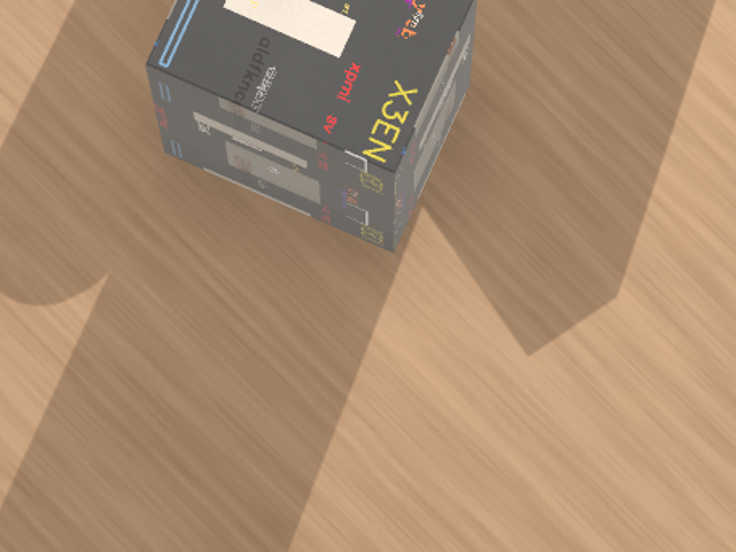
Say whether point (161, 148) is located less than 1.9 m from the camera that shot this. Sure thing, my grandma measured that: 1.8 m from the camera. yes
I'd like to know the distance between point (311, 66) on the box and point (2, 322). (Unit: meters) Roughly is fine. 0.2 m
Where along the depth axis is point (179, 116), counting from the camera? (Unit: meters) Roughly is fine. 1.7 m.
